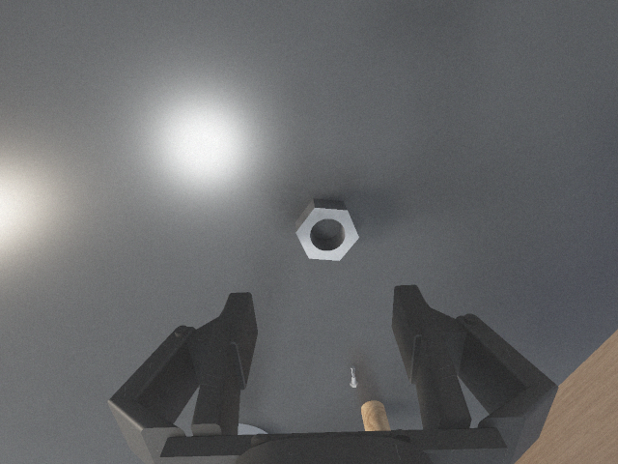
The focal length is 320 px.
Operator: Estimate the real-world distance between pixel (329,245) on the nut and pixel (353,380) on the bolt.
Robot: ~147 millimeters.
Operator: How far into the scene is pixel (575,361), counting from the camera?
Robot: ~304 millimeters.
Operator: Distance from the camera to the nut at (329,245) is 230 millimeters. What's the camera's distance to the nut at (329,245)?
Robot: 230 millimeters.
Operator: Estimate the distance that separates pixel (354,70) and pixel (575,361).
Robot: ~336 millimeters.
